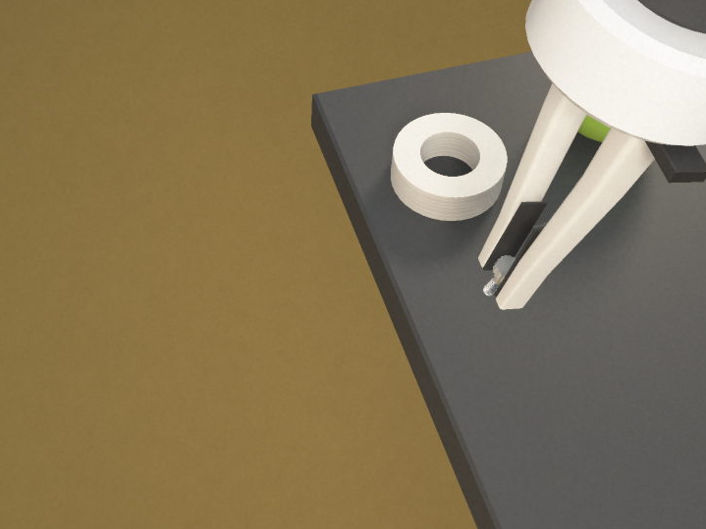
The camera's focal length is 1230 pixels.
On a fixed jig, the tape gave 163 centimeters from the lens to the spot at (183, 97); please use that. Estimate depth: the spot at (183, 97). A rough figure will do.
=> Relative to the camera, the spot at (183, 97) sits at a depth of 163 centimeters.
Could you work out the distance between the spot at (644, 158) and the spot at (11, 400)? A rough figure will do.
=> Straight-line distance, the spot at (644, 158) to the spot at (11, 400): 108 centimeters.
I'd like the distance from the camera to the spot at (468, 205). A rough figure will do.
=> Seen from the camera, the spot at (468, 205) lies at a depth of 57 centimeters.
